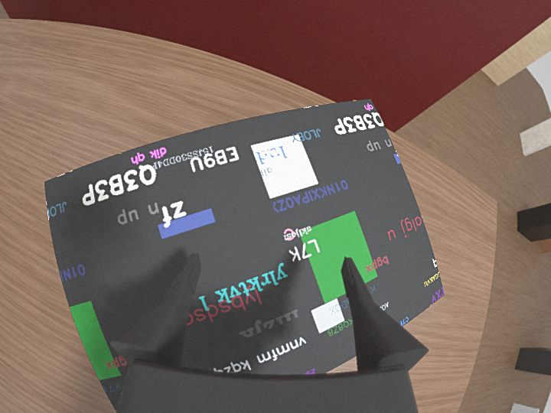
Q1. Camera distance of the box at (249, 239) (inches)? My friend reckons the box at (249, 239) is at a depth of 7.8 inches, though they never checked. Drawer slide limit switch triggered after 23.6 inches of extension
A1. 6 inches from the camera.

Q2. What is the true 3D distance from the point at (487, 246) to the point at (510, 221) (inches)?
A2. Close to 83.3 inches.

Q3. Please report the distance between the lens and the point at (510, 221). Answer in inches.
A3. About 63.7 inches from the camera.

